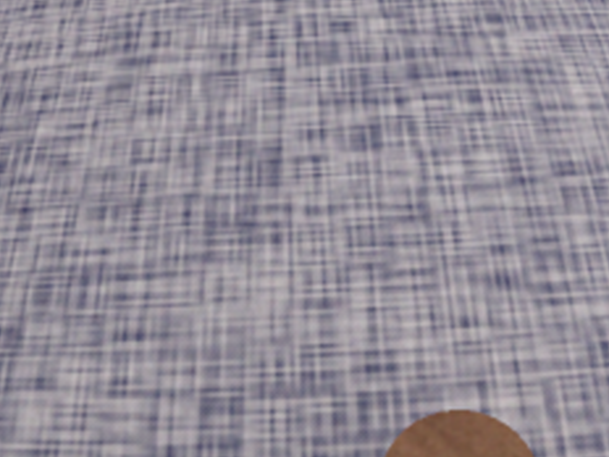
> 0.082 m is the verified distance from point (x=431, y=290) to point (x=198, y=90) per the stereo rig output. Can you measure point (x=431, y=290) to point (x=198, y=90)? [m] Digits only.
0.082
